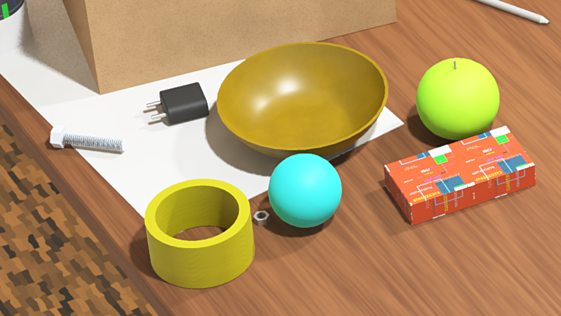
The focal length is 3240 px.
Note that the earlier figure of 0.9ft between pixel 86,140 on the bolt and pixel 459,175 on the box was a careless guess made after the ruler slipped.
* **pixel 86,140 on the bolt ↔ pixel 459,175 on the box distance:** 1.2ft
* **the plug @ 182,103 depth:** 10.1ft
